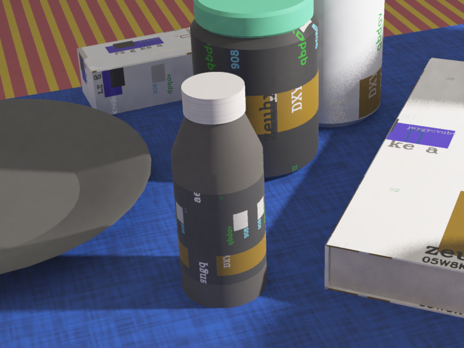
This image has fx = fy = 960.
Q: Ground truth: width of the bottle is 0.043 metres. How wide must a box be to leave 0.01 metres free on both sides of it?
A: It works out to 0.063 metres.
